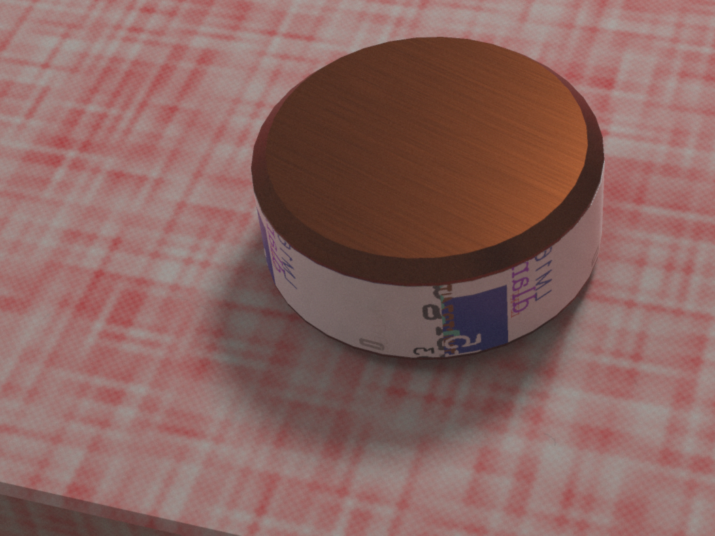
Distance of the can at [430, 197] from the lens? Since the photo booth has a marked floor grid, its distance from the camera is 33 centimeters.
33 centimeters
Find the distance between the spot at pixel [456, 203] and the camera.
32.8 centimeters
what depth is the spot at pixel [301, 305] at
34.3 centimeters
